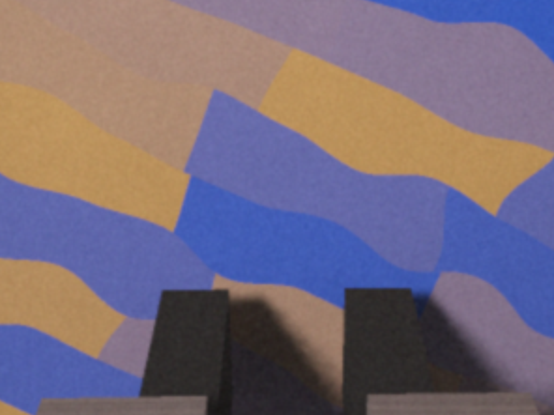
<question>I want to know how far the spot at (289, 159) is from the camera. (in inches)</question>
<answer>around 5.8 inches</answer>
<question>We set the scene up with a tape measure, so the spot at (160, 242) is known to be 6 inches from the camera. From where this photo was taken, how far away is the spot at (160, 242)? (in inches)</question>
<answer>6 inches</answer>
